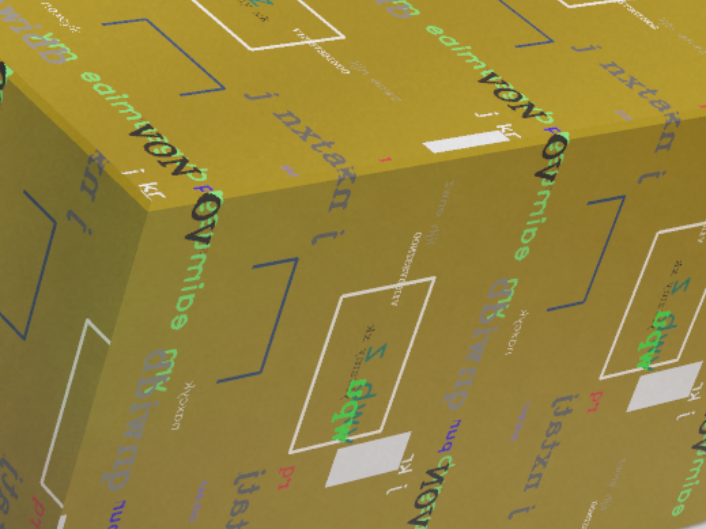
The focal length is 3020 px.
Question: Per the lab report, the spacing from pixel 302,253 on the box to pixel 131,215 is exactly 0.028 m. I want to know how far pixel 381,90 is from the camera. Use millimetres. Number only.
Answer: 380

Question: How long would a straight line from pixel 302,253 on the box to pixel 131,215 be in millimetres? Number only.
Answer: 28

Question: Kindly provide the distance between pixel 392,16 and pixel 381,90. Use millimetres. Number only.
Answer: 21

